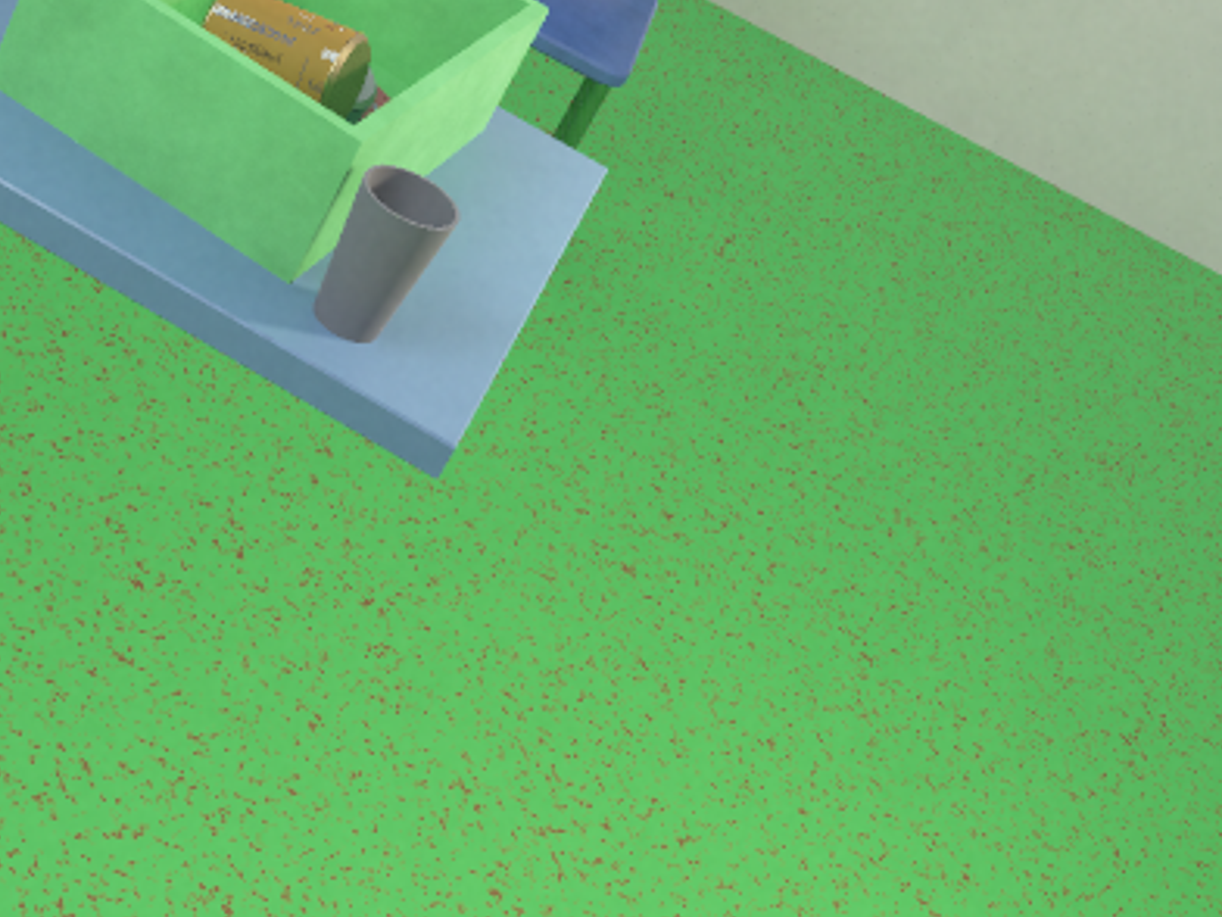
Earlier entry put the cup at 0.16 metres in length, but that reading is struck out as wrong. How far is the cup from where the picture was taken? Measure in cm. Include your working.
Real size ≈ 11.8 cm
Edges: (342, 334), (422, 175)
Size in pixels = √((422 − 342)² + (334 − 175)²) = 178 px
Focal length ≈ 2180 px
Depth = focal length × real size ÷ size in pixels = 2180 × 11.8 ÷ 178 = 144.5 cm
